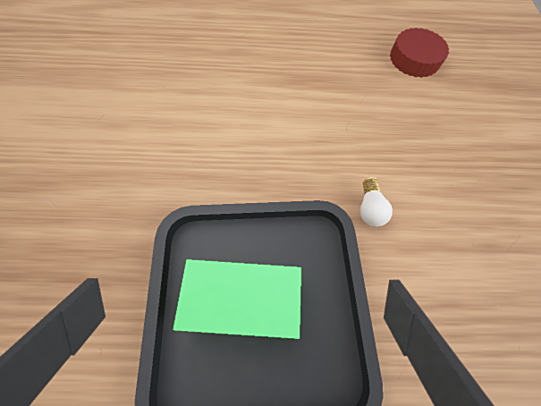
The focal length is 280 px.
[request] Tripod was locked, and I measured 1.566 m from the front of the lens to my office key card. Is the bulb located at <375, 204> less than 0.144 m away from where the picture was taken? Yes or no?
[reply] No.
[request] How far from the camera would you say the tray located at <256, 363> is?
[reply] About 0.176 m.
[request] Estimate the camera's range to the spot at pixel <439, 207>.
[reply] About 0.223 m.
